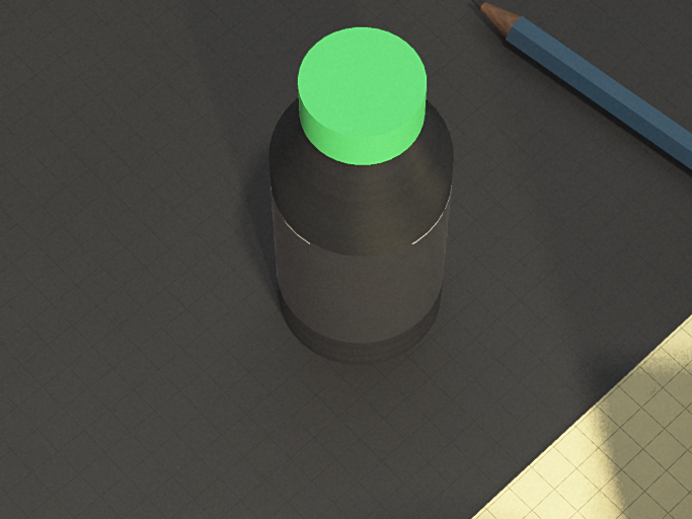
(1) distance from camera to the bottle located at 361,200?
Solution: 19.3 inches
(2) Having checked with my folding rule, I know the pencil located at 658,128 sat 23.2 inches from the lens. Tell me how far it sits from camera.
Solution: 23.2 inches
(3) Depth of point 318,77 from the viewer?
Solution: 18.8 inches
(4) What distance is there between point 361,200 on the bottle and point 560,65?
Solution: 5.2 inches
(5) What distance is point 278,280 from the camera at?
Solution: 22 inches
